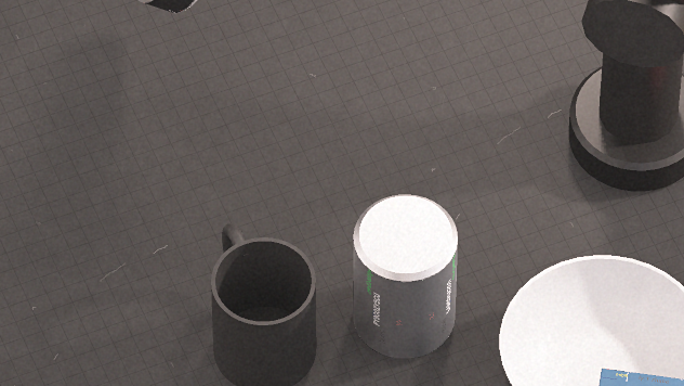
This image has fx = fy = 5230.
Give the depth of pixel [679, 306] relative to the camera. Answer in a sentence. It's roughly 3.77 metres from the lens.
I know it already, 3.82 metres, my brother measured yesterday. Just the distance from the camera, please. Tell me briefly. 3.82 metres, as you mentioned.
